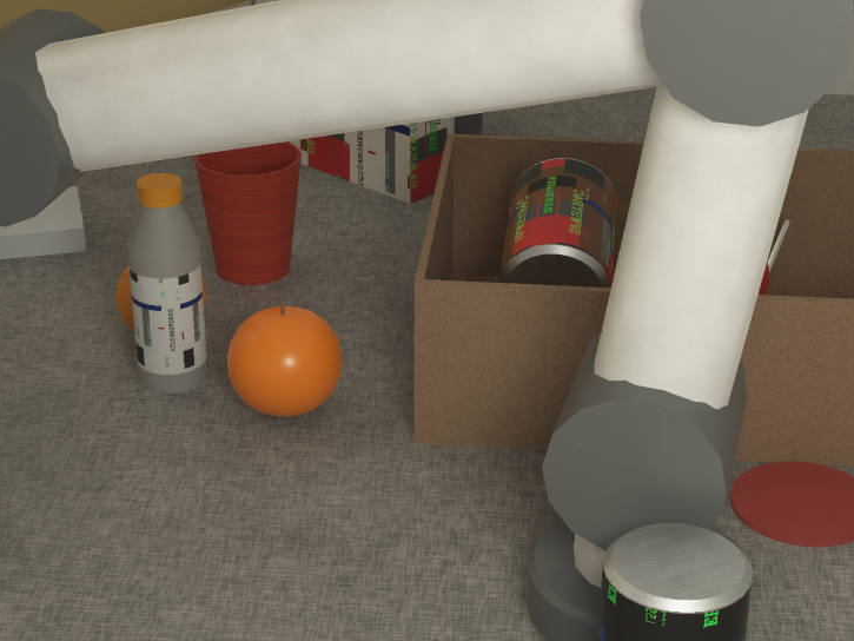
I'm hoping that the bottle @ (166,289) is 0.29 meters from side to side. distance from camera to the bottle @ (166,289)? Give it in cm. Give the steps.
Real span ≈ 4.8 cm
Edge pixels: (131, 285), (202, 280)
Span in the image = √((202 - 131)² + (285 - 280)²) = 71 px
Focal length ≈ 1750 px
Depth = focal length × real span / span in the image = 1750 × 4.8 / 71 = 118.3 cm
